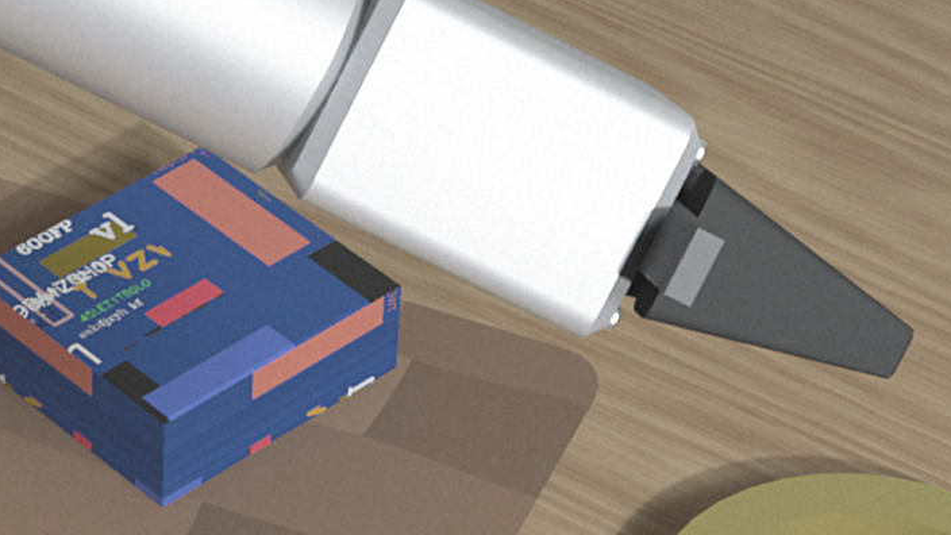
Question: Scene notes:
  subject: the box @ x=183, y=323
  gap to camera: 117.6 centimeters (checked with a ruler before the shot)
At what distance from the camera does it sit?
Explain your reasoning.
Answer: Distance from the camera ≈ 117.6 cm (given)
There's nothing to calculate: the depth is 117.6 cm.
